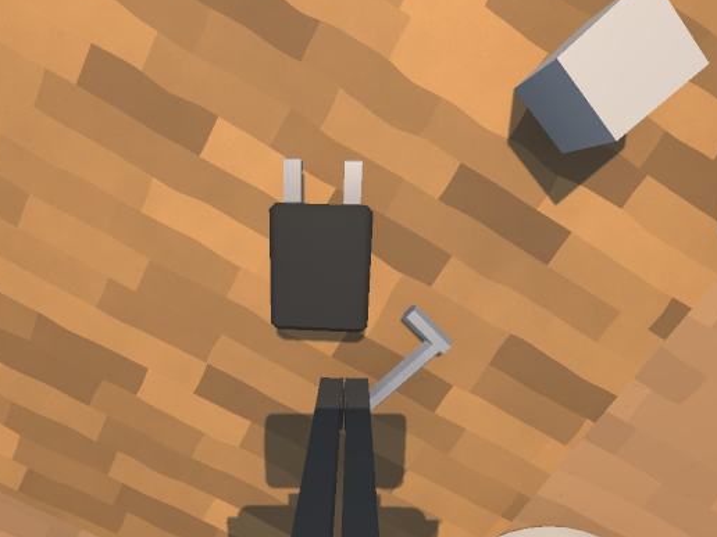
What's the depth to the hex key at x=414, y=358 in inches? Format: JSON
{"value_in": 6.1}
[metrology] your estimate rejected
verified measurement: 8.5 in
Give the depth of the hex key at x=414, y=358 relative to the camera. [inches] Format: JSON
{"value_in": 8.5}
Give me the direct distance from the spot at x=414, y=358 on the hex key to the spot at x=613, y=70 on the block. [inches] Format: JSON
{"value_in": 6.3}
